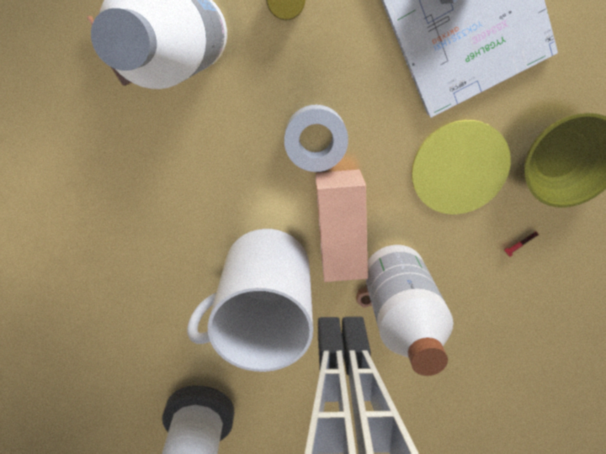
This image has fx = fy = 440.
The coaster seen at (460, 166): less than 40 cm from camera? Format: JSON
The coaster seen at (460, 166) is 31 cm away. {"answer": true}
